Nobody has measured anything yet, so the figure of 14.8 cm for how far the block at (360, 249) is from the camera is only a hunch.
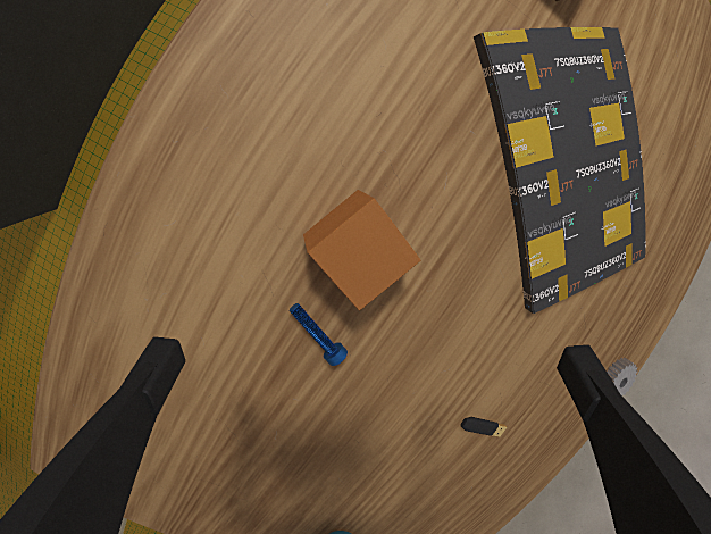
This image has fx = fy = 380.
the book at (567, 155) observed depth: 23 cm
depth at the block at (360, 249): 19.1 cm
